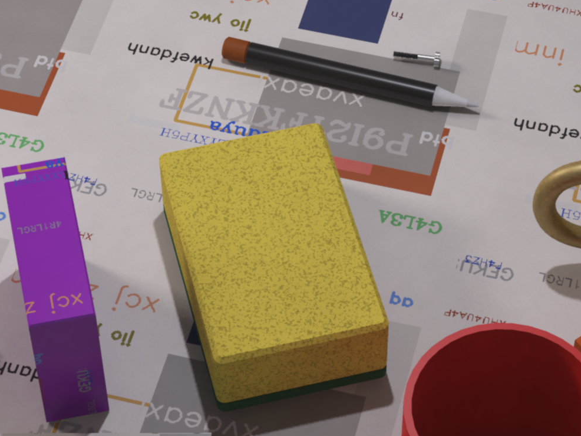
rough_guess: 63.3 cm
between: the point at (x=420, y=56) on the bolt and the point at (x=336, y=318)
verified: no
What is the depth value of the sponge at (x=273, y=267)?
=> approx. 89.8 cm
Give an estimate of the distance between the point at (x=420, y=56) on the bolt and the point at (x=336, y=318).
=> approx. 18.3 cm
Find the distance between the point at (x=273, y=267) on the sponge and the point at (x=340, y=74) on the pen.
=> approx. 14 cm
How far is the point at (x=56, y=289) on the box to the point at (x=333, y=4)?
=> approx. 25.9 cm
